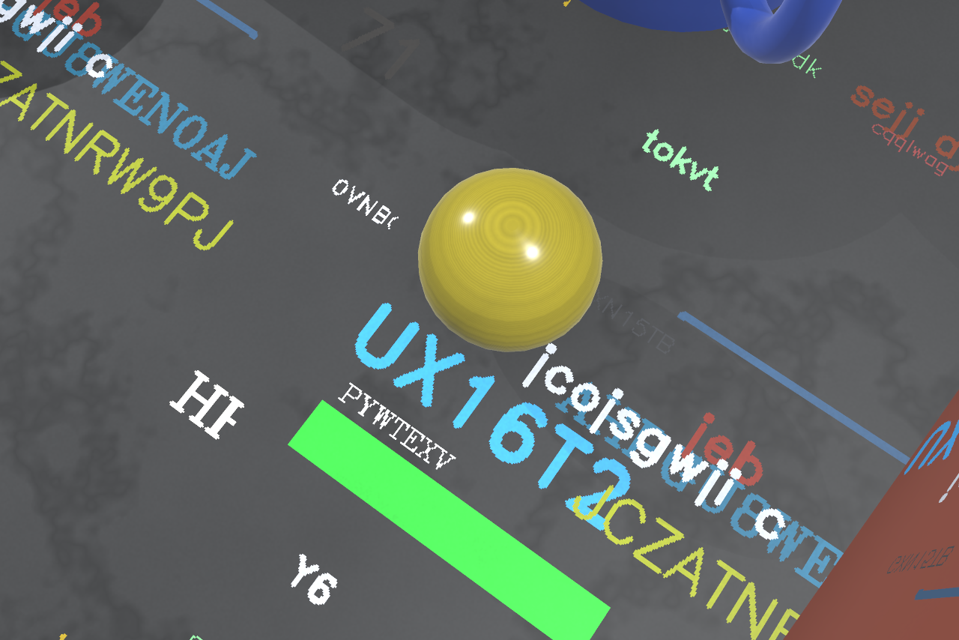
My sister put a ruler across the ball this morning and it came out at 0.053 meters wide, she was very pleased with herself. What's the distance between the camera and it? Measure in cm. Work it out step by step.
Real span = 5.3 cm (as stated)
Opposite edges: (418, 260), (601, 260)
Span in pixels = 601 − 418 = 183 px
Focal length ≈ 1030 px
Distance = focal length × real span ÷ span in pixels = 1030 × 5.3 ÷ 183 = 29.8 cm
